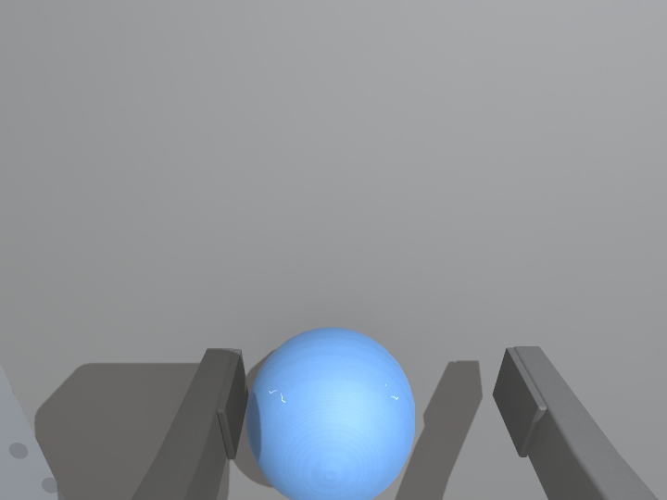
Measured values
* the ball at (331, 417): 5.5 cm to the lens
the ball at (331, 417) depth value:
5.5 cm.
